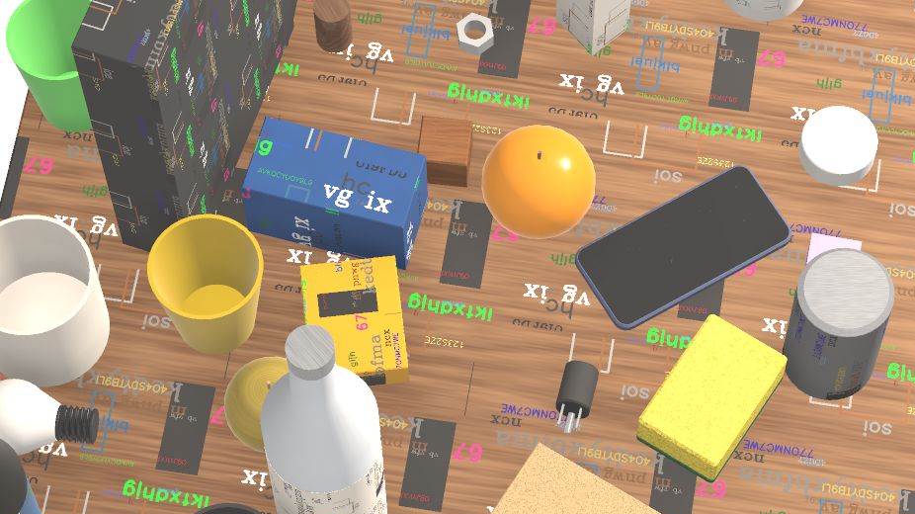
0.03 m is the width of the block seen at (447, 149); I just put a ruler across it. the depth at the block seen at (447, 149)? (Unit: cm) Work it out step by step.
Actual size: about 3.0 cm (your figure)
Endpoints: (418, 148), (470, 154)
Apparent size = sqrt((470 - 418)^2 + (154 - 148)^2) = 52 px
Focal length: about 3010 px
Depth = focal length * actual size / apparent size = 3010 * 3.0 / 52 = 173.7 cm
